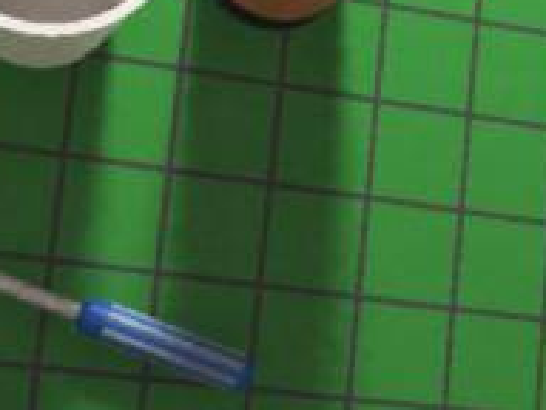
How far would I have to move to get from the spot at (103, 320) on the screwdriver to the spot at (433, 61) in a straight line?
6.4 inches.

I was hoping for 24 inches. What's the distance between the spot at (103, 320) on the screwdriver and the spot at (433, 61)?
6.4 inches.

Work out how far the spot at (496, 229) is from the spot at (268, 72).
4.2 inches.

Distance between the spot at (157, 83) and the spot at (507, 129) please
5.4 inches.

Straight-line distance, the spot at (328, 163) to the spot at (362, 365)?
3 inches.

